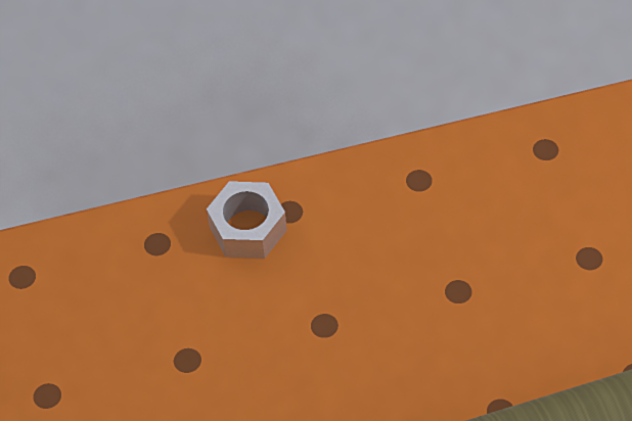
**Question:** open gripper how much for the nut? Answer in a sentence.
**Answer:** Width-wise, the nut comes in at 2.2 cm.

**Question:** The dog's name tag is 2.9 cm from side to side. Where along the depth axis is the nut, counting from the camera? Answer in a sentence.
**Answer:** The nut has a depth from the camera of 52.1 cm.

